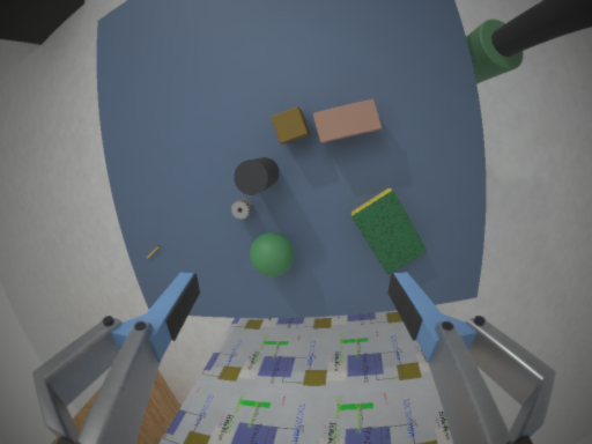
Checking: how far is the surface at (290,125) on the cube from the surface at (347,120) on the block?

0.075 m

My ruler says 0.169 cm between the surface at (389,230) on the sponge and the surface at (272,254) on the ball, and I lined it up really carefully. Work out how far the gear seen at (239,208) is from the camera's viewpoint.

0.408 m

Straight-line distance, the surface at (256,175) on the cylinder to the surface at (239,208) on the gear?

0.092 m

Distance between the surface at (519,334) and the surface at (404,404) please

1.188 m

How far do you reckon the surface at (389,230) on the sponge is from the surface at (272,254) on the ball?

It looks closer to 0.169 m, so I'd double-check that 0.169 cm.

